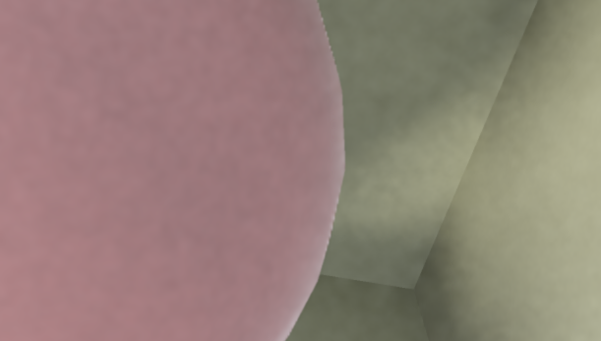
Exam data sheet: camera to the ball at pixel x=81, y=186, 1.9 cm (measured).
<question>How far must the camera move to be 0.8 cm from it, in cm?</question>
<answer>1.1</answer>
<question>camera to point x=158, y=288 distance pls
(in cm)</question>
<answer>2.2</answer>
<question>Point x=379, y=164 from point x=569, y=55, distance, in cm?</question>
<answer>2.4</answer>
